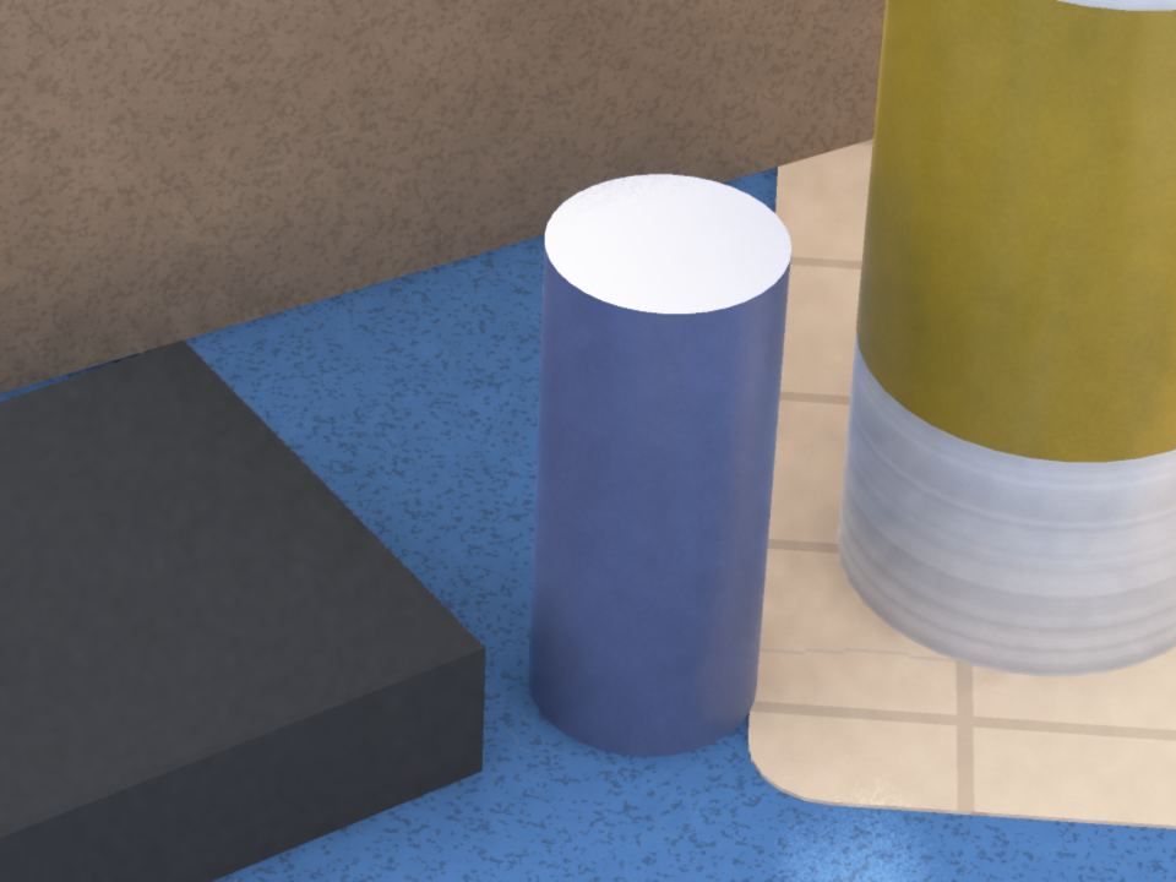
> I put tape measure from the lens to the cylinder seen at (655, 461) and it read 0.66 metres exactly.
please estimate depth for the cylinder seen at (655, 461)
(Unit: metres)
0.66
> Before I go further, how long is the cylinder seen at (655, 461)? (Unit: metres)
0.097
